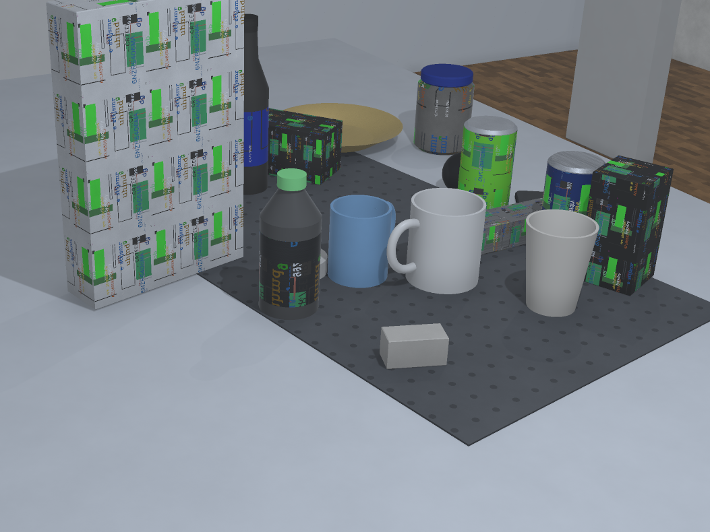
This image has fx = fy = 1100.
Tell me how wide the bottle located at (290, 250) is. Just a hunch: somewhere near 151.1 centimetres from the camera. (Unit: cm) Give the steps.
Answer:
Depth: about 112.6 cm
Edge pixels: (260, 243), (320, 244)
Span in pixels = sqrt((320 - 260)^2 + (244 - 243)^2) = 60 px
True span = depth * span in pixels / focal length = 112.6 * 60 / 1100 = 6.1 cm
